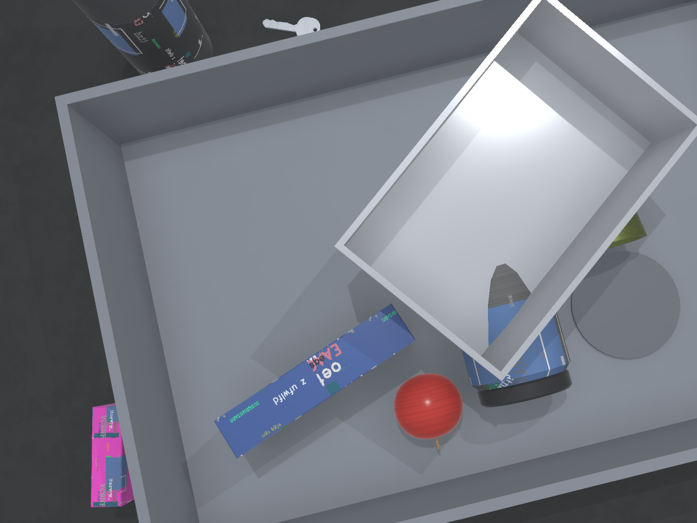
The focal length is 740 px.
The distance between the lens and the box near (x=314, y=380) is 58.8 centimetres.
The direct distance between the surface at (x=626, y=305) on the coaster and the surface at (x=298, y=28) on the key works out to 41.2 centimetres.
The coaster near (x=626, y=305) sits 67 centimetres from the camera.
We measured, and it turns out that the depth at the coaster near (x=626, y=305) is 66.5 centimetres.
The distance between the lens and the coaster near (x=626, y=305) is 66.5 centimetres.
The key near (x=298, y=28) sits 72.2 centimetres from the camera.
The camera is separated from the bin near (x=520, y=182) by 59.5 centimetres.
